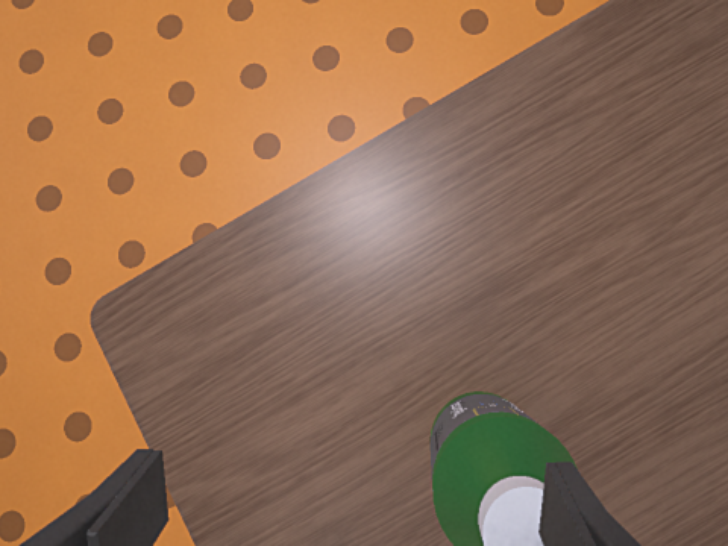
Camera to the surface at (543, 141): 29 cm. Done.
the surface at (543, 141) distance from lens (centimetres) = 29
